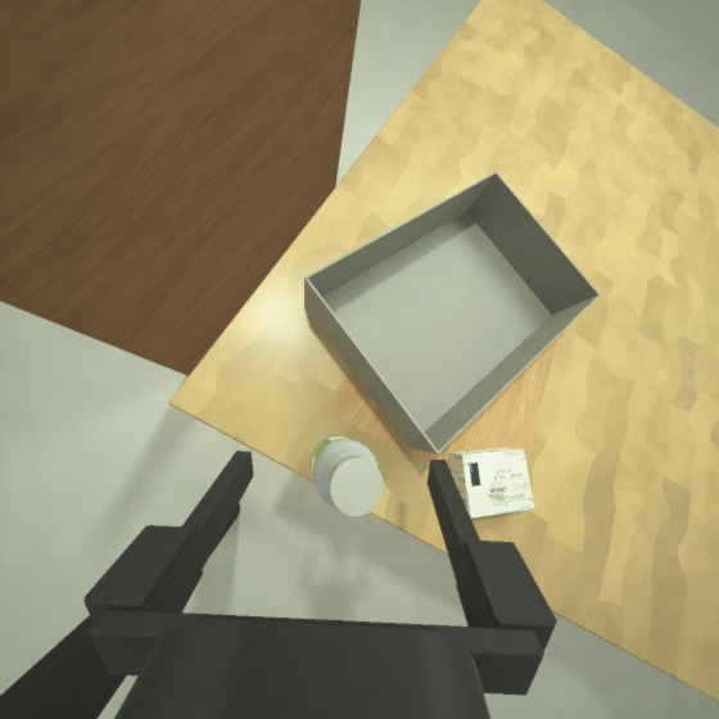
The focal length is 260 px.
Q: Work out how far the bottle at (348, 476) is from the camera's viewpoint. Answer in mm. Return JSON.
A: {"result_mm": 144}
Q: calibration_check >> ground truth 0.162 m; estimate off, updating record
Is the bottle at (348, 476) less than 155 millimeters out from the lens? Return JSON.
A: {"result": false}
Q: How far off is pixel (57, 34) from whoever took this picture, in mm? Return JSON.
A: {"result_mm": 308}
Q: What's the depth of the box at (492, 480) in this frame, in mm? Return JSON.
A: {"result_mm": 287}
